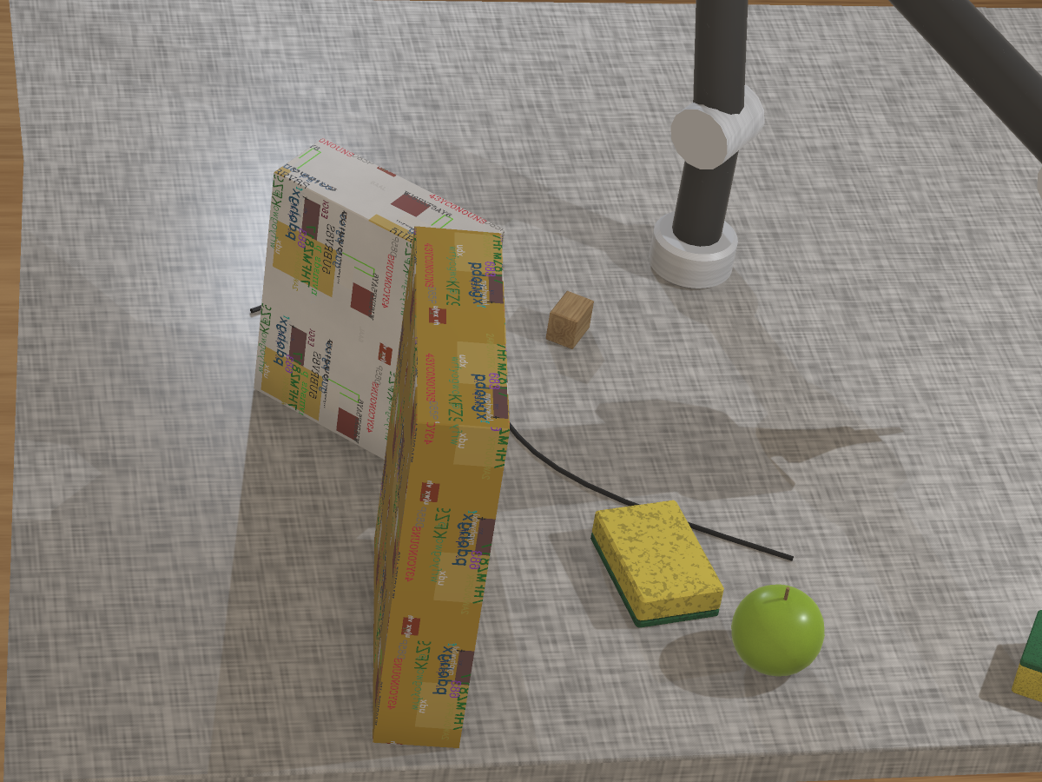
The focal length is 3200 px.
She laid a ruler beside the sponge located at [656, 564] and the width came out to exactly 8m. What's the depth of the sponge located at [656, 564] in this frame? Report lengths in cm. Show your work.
8m can't be right, so I'll go by the picture.
Physical span ≈ 6.8 cm
Edge pixels: (615, 584), (697, 542)
Apparent span = √((697 − 615)² + (584 − 542)²) = 92 px
Distance = focal length × physical span / apparent span = 3200 × 6.8 / 92 = 236.5 cm
